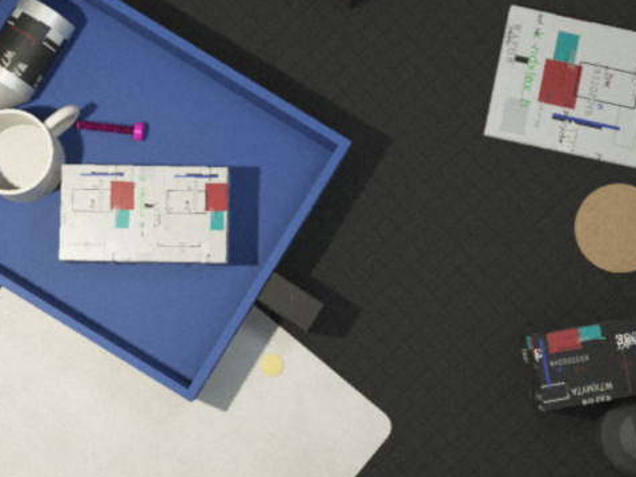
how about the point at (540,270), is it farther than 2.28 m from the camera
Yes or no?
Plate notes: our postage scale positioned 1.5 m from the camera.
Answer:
no
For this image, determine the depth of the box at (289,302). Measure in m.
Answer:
about 1.4 m
